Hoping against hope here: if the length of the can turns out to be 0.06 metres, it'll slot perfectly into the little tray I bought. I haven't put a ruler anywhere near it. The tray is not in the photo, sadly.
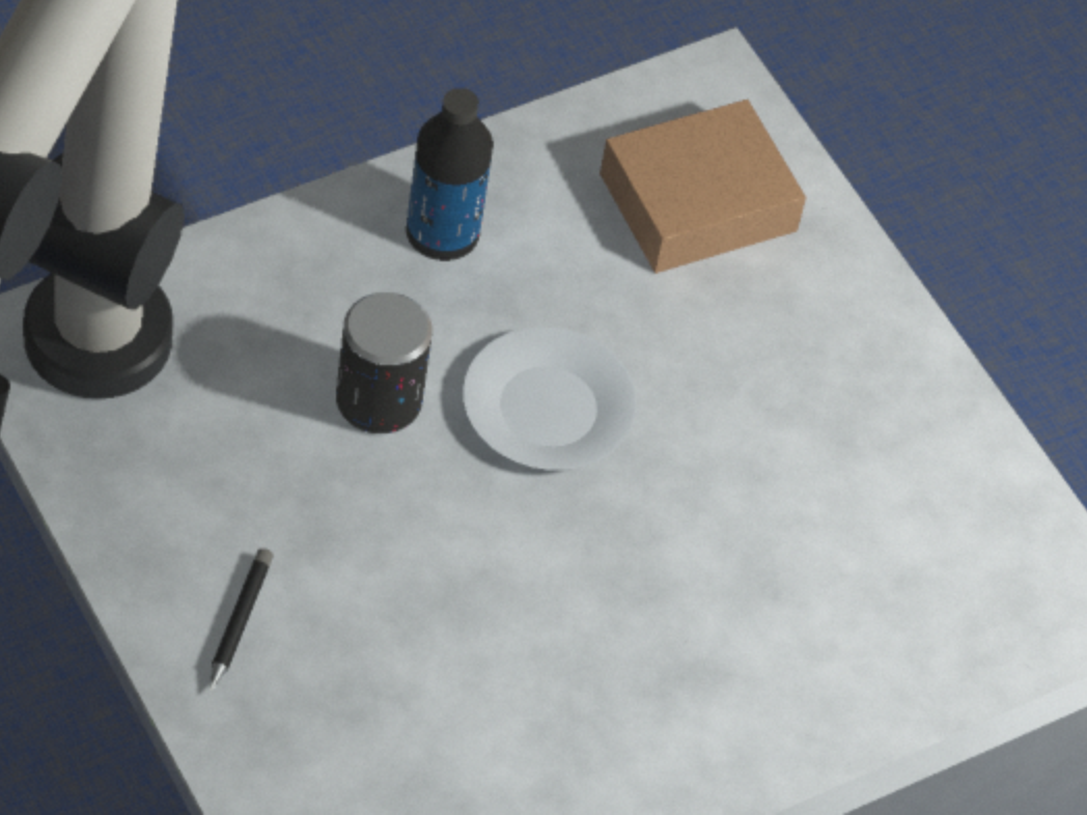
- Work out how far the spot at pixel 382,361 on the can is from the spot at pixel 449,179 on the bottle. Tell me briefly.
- 0.2 metres
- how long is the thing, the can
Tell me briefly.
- Maybe 0.12 metres.
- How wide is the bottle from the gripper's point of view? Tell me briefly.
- Approximately 0.06 metres.
